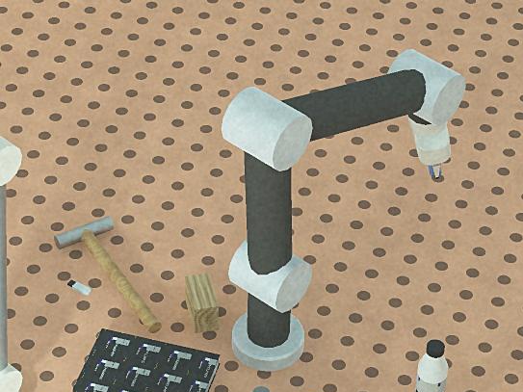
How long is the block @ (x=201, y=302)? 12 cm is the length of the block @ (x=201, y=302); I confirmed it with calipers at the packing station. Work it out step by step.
Actual span ~ 12.0 cm (your figure)
There's nothing to calculate: the length is 12.0 cm.
